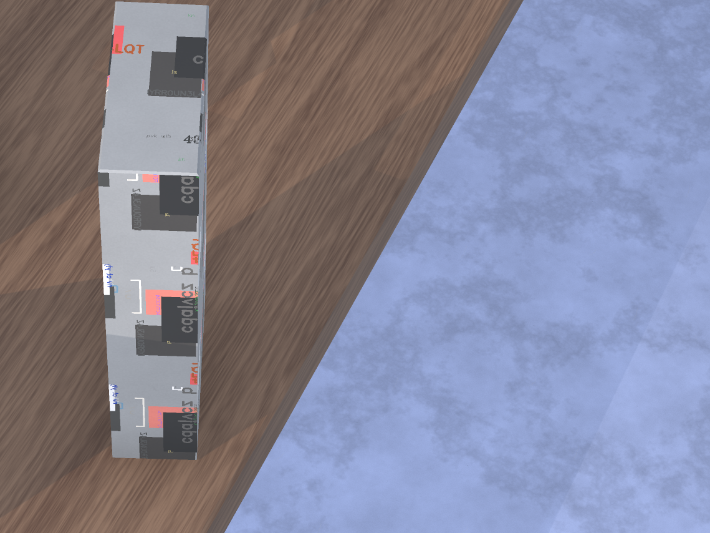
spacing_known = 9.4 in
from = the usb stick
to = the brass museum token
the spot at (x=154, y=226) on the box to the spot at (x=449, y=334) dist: 54 in
